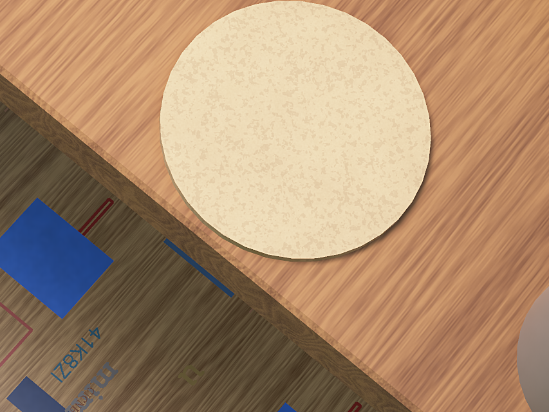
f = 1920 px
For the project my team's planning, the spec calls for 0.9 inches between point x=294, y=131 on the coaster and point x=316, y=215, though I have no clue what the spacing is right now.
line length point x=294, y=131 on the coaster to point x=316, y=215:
1.3 inches
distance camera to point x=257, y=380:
54.8 inches
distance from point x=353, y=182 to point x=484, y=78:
2.6 inches
